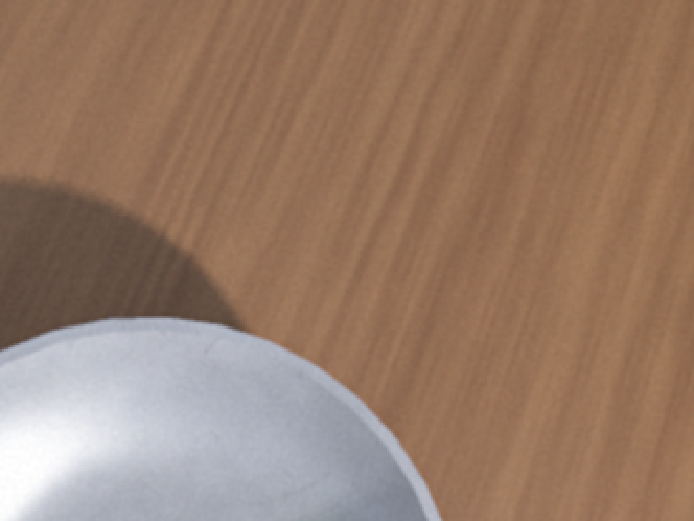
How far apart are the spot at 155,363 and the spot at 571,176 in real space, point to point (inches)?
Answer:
5.7 in.
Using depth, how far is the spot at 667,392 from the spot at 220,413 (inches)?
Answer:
5.5 in.
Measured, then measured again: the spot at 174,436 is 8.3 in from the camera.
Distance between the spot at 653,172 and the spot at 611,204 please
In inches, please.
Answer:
0.7 in.
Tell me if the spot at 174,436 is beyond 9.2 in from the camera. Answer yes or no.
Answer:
No.
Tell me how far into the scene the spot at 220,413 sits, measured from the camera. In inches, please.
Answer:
8.3 in.
